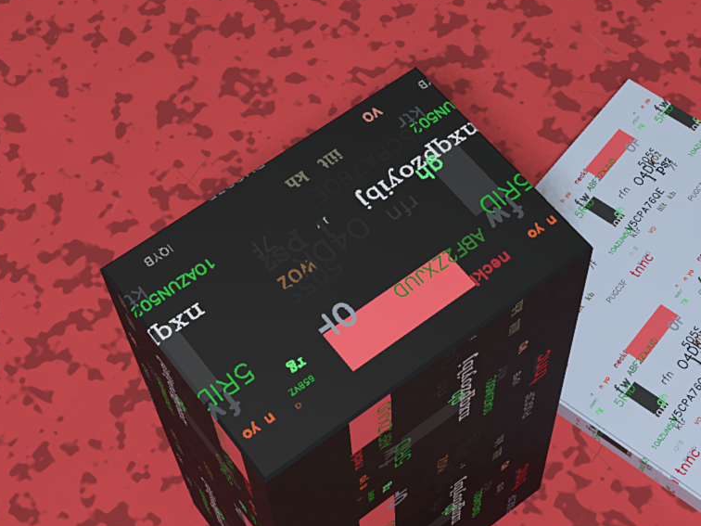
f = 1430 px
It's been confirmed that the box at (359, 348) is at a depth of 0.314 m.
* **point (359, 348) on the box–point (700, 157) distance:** 0.241 m
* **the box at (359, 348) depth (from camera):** 0.314 m
